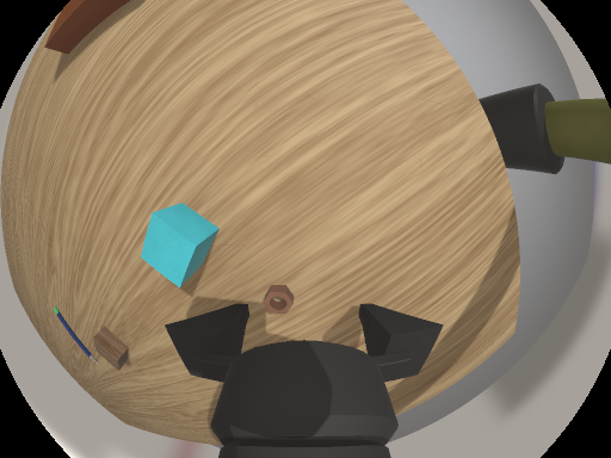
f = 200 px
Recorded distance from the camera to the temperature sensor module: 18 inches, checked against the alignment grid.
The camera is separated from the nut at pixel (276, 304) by 4.8 inches.
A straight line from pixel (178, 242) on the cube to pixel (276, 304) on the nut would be 2.8 inches long.
